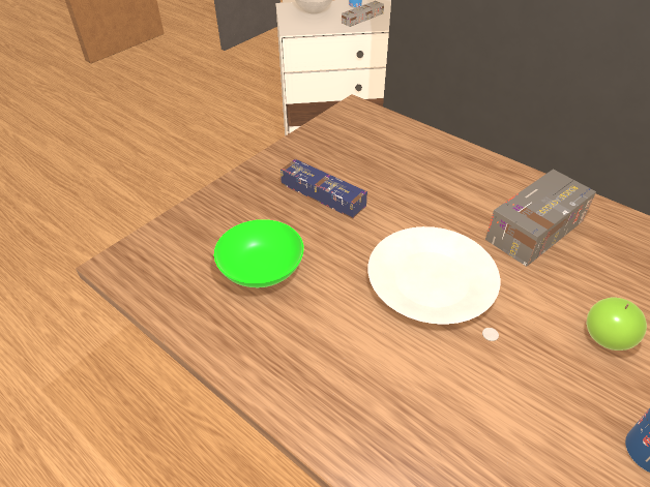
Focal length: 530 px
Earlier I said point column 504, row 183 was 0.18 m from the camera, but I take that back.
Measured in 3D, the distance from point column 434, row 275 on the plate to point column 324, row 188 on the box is 0.28 m.
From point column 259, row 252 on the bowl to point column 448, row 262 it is 0.344 m.
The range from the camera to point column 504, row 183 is 1.123 m.
